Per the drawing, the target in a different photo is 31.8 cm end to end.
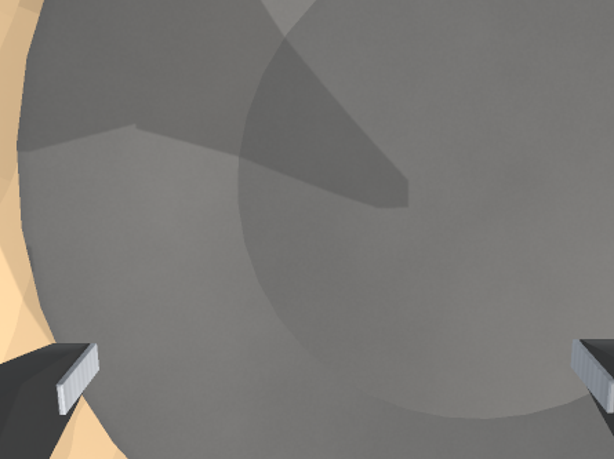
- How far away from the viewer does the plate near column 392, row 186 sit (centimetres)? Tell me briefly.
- Depth: 16.1 cm.
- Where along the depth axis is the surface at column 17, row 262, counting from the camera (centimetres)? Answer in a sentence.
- The camera is 17.2 cm from the surface at column 17, row 262.
